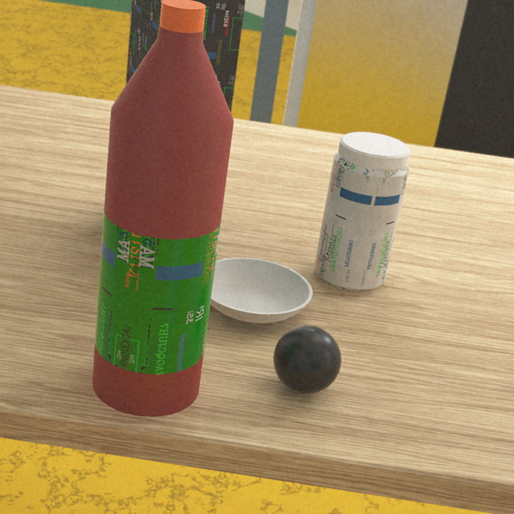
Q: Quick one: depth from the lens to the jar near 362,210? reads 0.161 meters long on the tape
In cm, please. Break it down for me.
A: Physical size ≈ 16.1 cm (from the question)
Edge pixels: (346, 290), (377, 133)
Size in pixels = √((377 − 346)² + (290 − 133)²) = 160 px
Focal length ≈ 950 px
Distance = focal length × physical size / size in pixels = 950 × 16.1 / 160 = 95.6 cm
